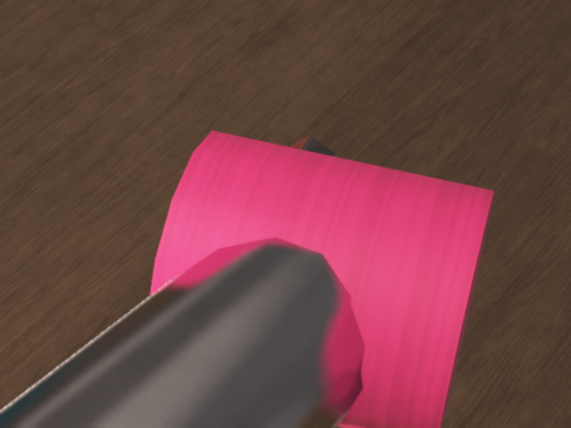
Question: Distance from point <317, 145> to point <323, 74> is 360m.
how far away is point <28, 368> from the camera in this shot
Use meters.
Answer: Its depth is about 1.88m.

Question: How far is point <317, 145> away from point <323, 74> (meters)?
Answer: Roughly 1.669m. The 360m figure must have the wrong number or unit.

